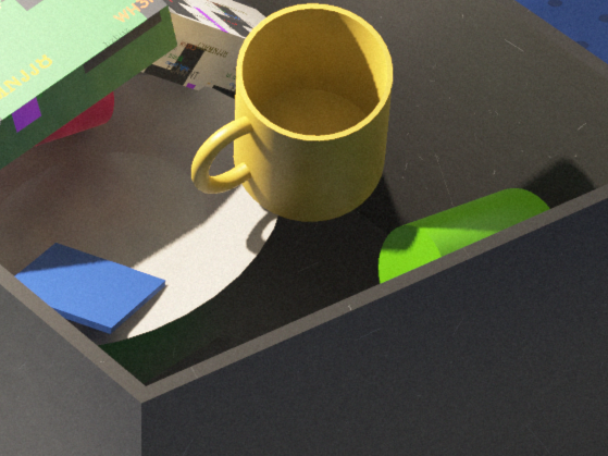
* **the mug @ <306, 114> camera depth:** 2.69 meters
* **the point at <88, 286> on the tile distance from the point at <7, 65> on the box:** 0.13 meters
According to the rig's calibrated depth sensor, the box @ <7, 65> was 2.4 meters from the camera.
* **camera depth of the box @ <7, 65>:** 2.4 meters
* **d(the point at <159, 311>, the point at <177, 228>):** 0.08 meters
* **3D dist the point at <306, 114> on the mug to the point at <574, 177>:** 0.15 meters
